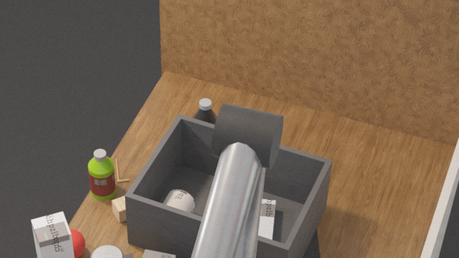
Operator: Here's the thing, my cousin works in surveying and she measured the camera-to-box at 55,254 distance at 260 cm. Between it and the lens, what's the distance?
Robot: The camera is 260 cm from the box at 55,254.
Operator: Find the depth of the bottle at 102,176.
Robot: That's 287 cm.
